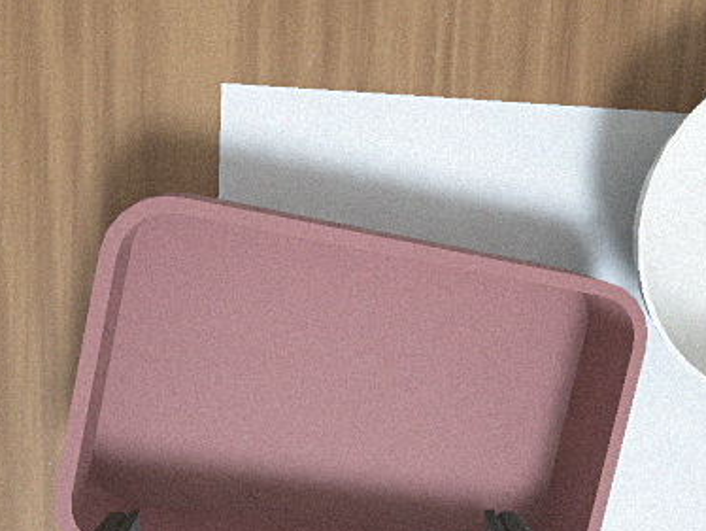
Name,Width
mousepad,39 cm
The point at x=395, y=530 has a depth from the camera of 34 cm.
